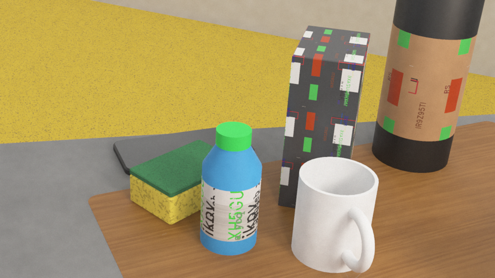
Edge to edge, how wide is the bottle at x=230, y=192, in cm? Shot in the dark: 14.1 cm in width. 5 centimetres
